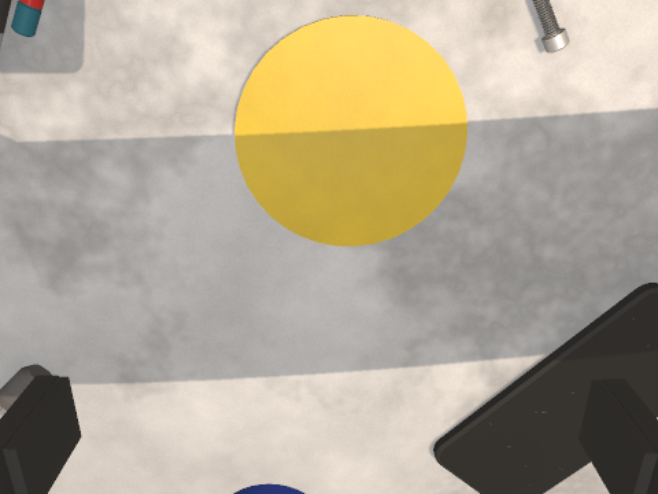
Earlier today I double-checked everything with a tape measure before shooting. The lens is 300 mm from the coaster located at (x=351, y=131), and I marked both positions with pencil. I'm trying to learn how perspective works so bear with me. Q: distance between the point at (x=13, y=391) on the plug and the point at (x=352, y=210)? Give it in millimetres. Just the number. 253
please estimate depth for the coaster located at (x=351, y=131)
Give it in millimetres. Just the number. 300
